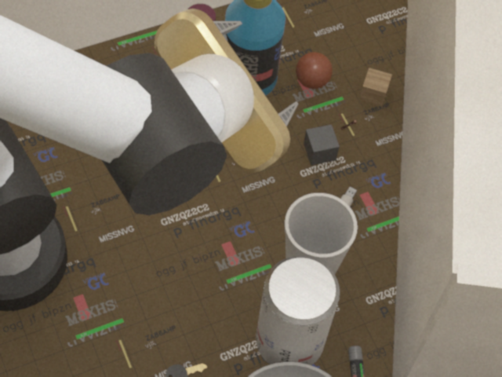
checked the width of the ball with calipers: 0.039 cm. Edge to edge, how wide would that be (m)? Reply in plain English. 0.039 cm can't be right. It looks like about 0.039 m.
